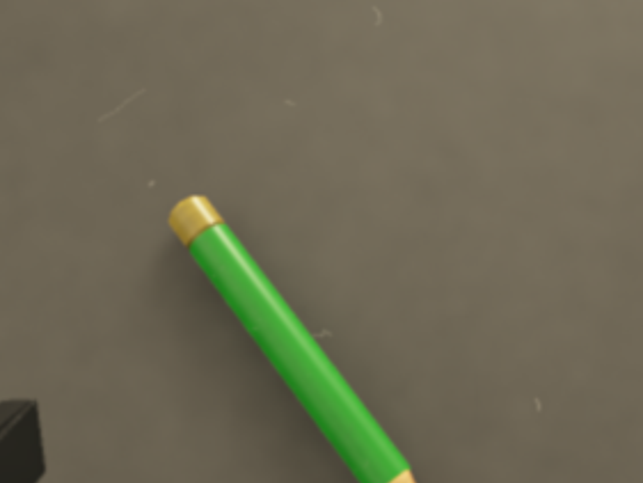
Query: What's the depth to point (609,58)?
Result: 9.5 in.
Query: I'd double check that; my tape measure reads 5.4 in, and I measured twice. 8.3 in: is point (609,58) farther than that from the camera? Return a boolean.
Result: False
